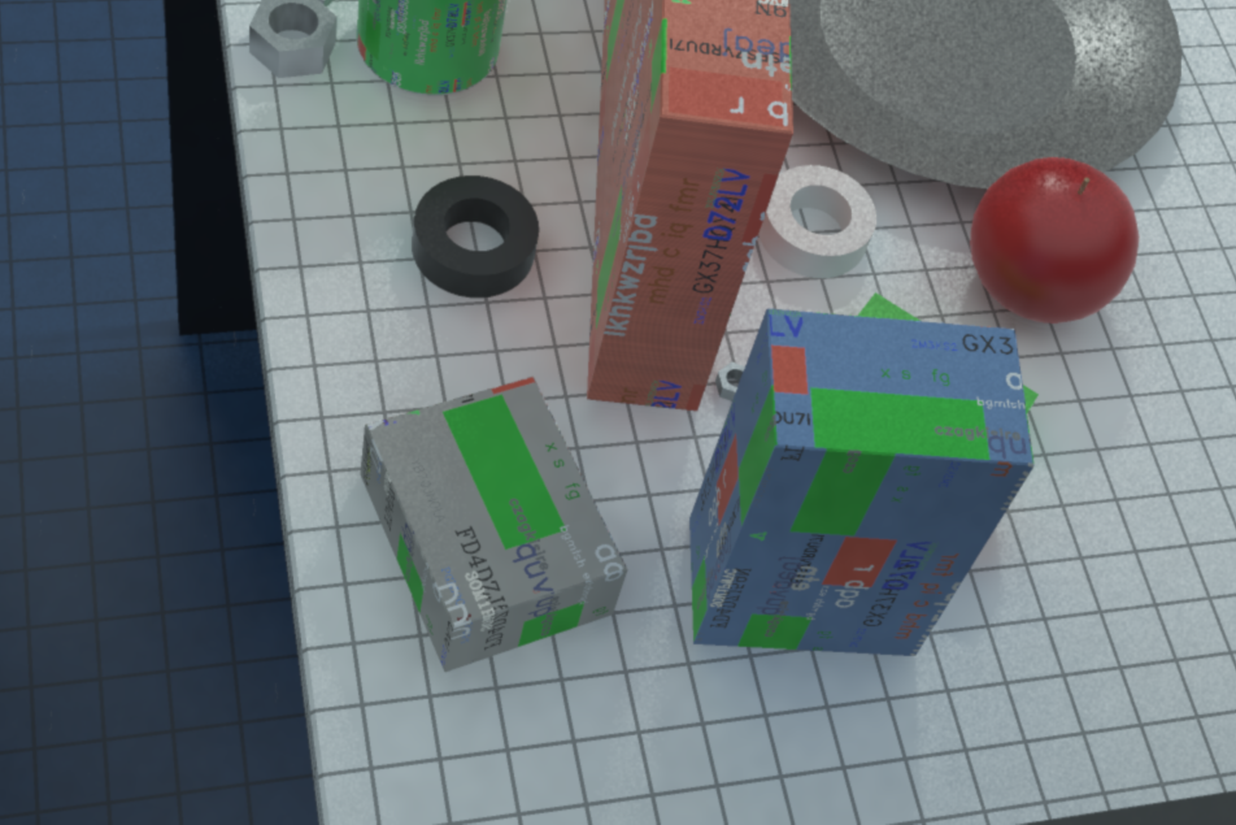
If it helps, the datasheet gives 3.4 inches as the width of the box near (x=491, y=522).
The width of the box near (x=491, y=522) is 3.4 inches.
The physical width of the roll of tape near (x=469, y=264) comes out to 2.3 inches.
